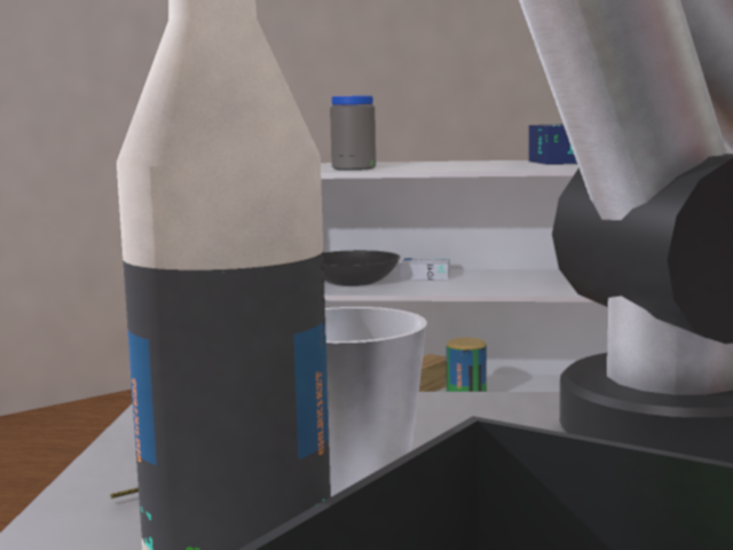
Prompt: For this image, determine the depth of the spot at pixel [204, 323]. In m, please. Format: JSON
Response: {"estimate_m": 0.345}

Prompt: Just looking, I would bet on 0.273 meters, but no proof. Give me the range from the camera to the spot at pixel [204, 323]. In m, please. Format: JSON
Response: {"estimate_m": 0.345}

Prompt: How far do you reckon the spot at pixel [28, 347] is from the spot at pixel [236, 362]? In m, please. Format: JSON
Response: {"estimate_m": 3.083}

